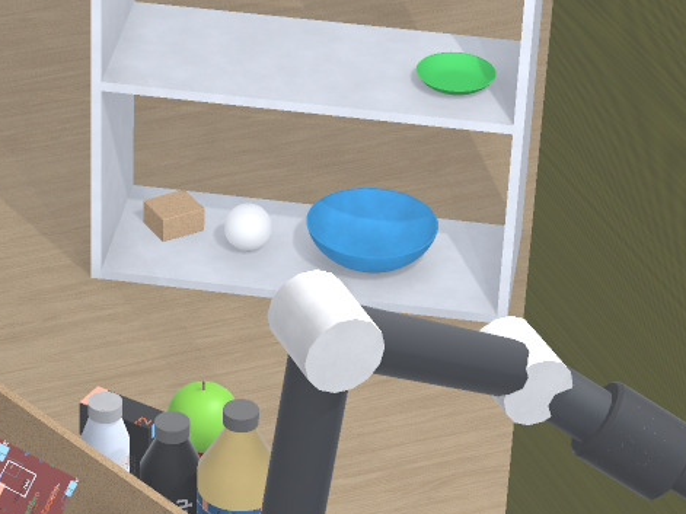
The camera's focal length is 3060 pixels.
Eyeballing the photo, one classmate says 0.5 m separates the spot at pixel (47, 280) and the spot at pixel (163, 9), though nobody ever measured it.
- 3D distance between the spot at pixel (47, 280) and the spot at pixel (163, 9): 0.4 m.
